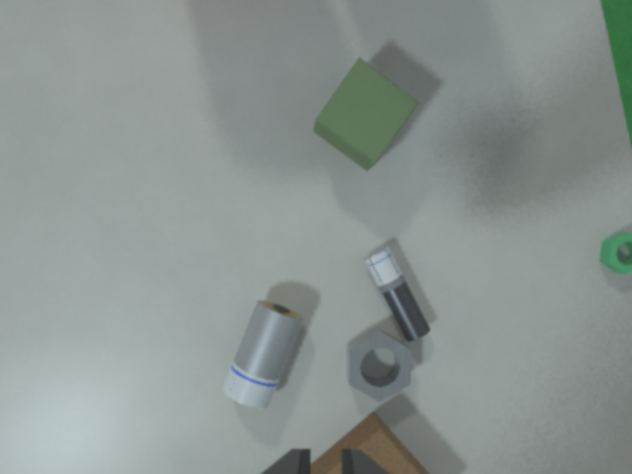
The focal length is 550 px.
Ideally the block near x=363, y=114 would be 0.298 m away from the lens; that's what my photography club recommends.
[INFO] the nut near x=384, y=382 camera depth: 0.285 m
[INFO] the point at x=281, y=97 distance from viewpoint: 0.291 m
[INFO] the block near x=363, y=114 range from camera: 0.258 m
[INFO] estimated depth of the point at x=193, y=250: 0.292 m
